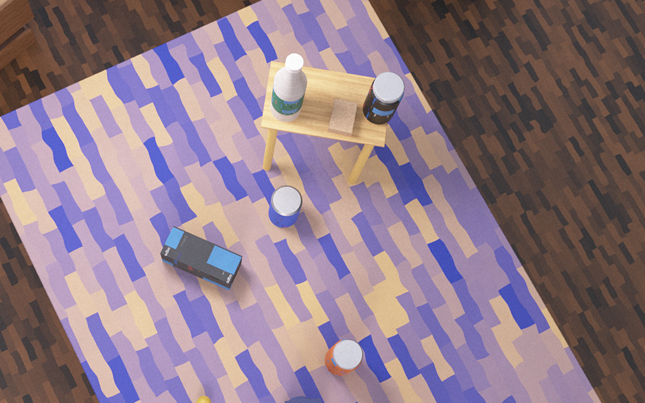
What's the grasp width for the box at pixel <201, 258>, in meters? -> 0.08m
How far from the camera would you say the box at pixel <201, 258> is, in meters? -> 2.03m
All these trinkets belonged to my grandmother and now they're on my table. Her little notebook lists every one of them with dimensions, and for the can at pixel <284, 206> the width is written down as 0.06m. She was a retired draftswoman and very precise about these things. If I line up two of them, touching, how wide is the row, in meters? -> 0.12m
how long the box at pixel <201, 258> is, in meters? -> 0.15m
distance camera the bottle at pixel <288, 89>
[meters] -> 1.66m
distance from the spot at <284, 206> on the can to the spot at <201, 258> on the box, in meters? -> 0.19m
